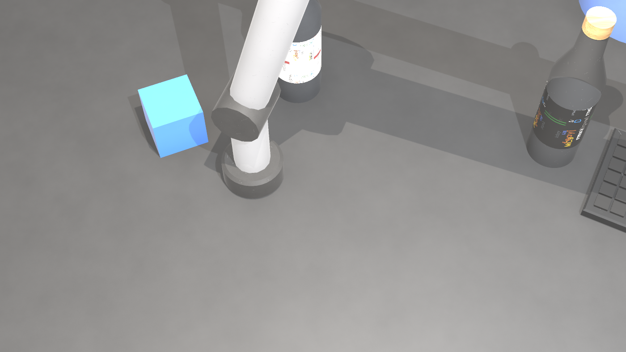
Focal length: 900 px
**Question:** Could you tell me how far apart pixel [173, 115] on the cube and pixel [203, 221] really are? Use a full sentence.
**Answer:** The Euclidean distance from pixel [173, 115] on the cube to pixel [203, 221] measures 0.128 metres.

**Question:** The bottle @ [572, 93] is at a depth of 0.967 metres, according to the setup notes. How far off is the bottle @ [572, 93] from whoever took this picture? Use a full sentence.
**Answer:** The bottle @ [572, 93] is at a depth of 0.967 metres.

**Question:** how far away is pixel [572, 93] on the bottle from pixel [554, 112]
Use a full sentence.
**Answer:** The segment joining pixel [572, 93] on the bottle and pixel [554, 112] has a length of 0.043 metres.

